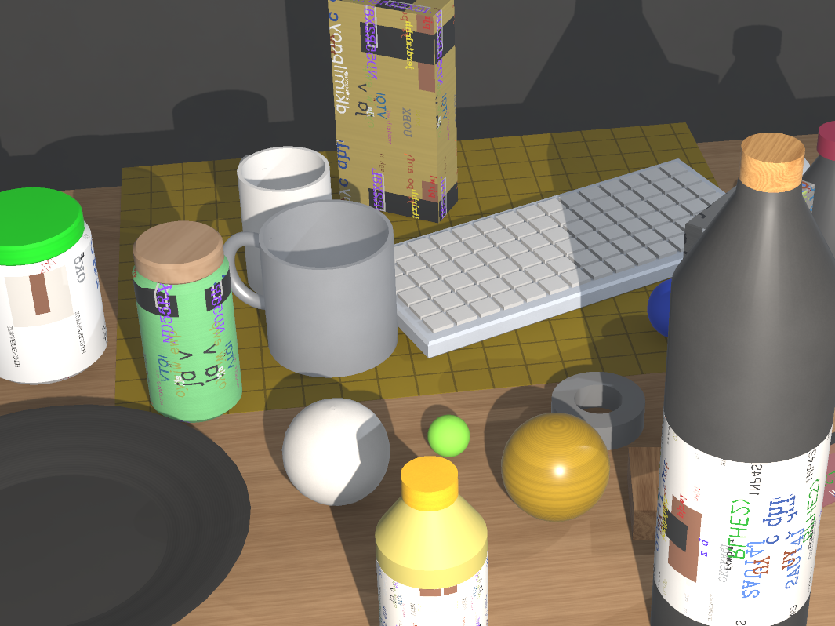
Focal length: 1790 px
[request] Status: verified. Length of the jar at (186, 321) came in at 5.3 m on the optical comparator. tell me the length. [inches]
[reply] I think there's been a mix-up: it looks like 5.3 inches, not 5.3 m.
